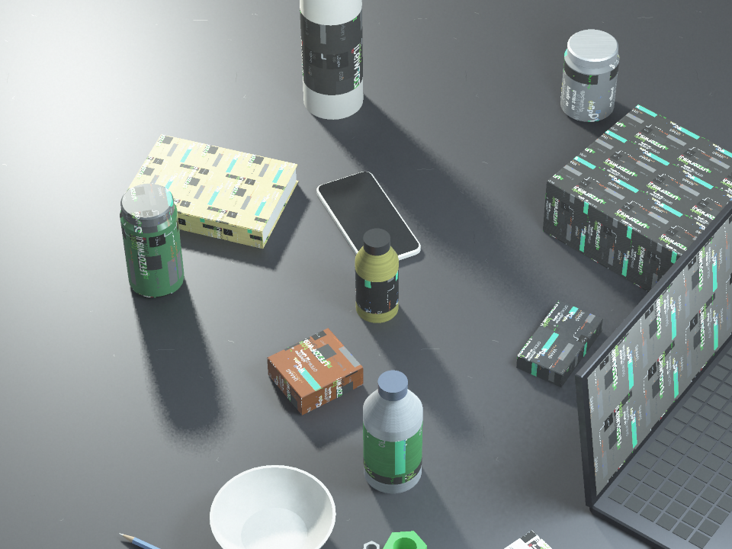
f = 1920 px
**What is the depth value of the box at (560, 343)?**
2.12 m

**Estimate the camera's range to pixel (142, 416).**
2.08 m

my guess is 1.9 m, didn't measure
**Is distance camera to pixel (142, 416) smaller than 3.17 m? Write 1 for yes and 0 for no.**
1

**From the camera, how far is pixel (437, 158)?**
2.37 m

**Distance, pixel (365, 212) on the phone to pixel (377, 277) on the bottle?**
0.19 m

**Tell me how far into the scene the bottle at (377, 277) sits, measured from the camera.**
2.12 m

